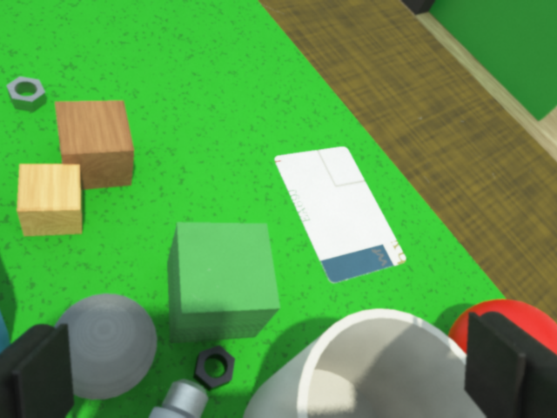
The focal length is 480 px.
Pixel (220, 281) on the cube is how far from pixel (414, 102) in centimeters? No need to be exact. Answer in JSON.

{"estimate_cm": 24}

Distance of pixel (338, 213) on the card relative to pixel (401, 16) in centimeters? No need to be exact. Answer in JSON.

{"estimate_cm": 24}

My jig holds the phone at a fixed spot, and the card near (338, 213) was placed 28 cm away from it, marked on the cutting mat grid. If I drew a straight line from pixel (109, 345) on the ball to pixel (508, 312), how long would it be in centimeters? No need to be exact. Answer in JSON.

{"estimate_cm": 17}

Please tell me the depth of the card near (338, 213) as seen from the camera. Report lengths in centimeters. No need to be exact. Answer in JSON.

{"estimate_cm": 28}

